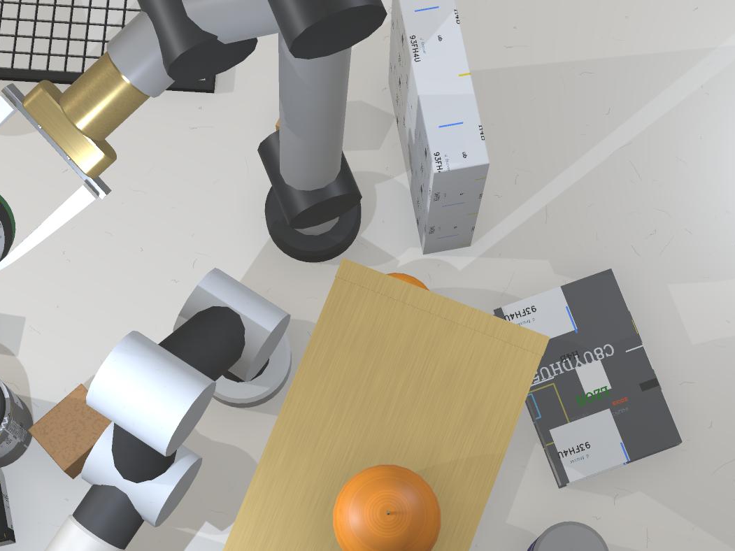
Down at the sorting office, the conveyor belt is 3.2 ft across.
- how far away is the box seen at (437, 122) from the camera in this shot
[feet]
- 5.1 ft
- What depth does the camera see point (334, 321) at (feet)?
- 4.6 ft
